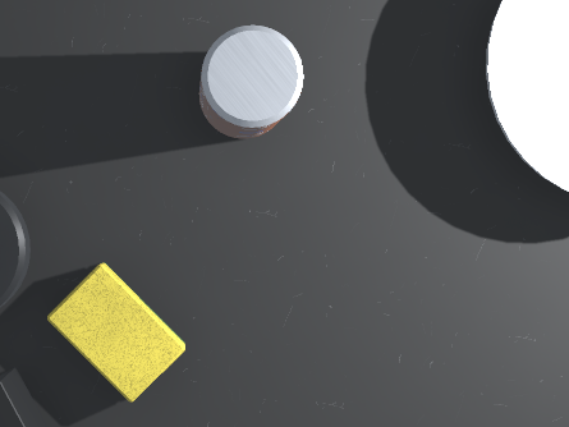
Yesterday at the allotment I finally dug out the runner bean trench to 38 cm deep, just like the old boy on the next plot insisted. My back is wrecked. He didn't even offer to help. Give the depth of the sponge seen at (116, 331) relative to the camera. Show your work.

Real size ≈ 5.9 cm
Opposite edges: (88, 360), (145, 303)
Size in pixels = √((145 − 88)² + (360 − 303)²) = 81 px
Focal length ≈ 1150 px
Distance from the camera = focal length × real size / size in pixels = 1150 × 5.9 / 81 = 83.8 cm
